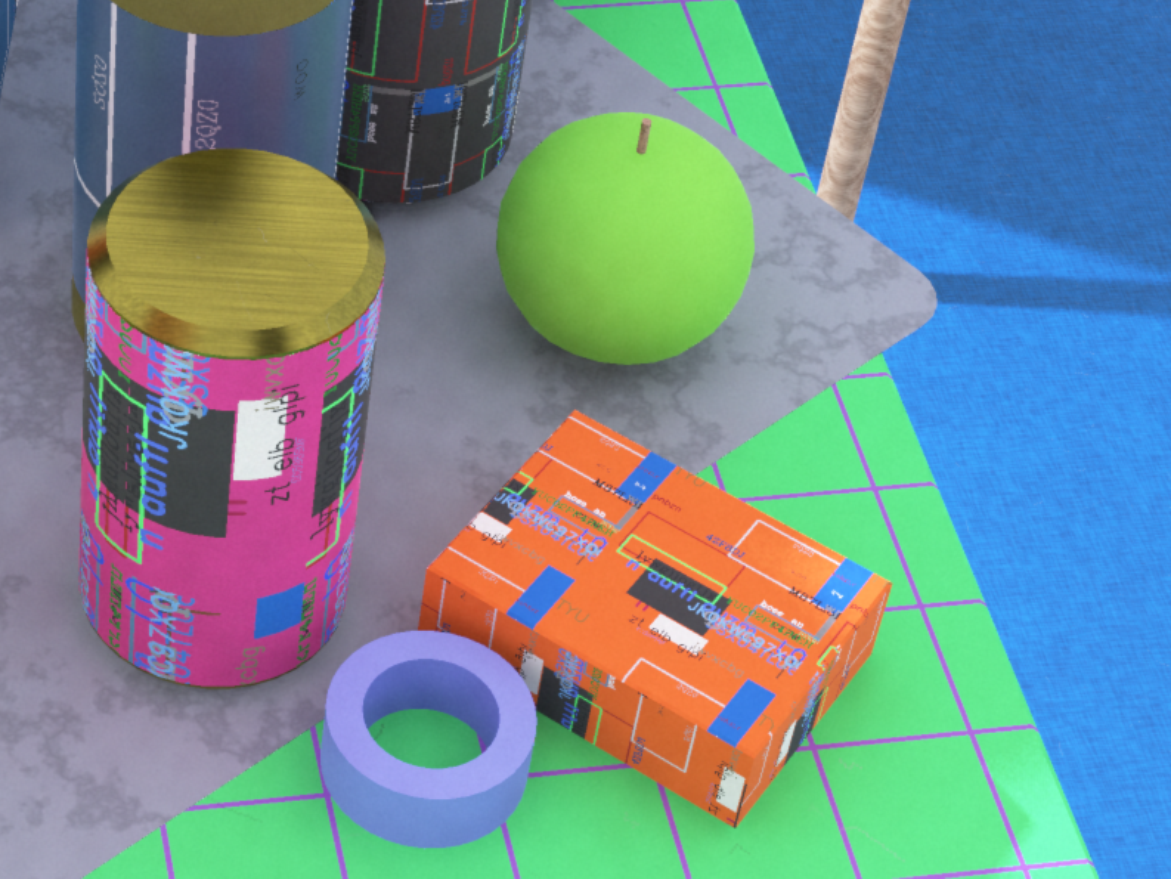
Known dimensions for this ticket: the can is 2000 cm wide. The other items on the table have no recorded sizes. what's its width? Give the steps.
2000 cm can't be right, so I'll go by the picture.
Distance ≈ 72.4 cm
Edge pixels: (84, 414), (367, 421)
Span in pixels = √((367 − 84)² + (421 − 414)²) = 283 px
Focal length ≈ 3210 px
True span = distance × span in pixels / focal length = 72.4 × 283 / 3210 = 6.4 cm
